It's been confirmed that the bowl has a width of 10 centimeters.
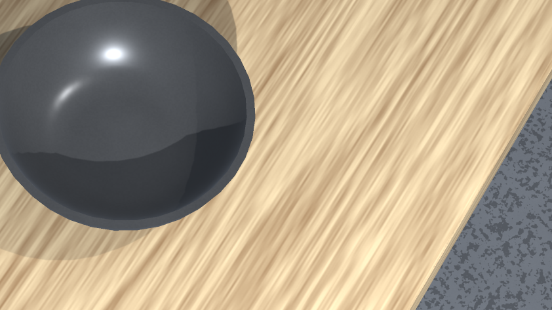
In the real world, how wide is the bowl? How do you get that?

True size ~ 10.0 cm (as stated)
Answer: 10.0 cm
